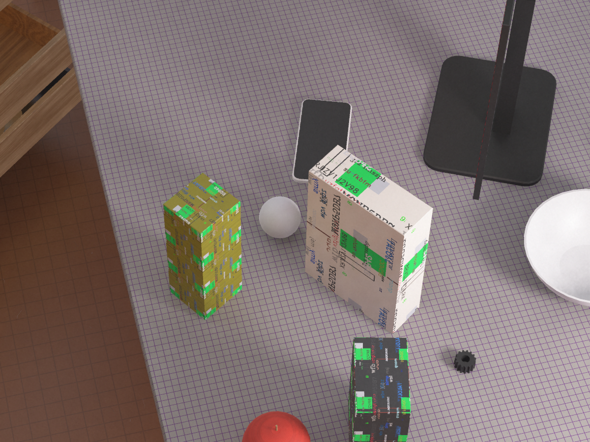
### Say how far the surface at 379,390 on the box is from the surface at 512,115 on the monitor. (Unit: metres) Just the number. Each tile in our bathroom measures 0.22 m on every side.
0.56

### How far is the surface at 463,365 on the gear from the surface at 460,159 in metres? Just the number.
0.34

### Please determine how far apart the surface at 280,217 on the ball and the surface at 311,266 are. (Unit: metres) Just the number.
0.08

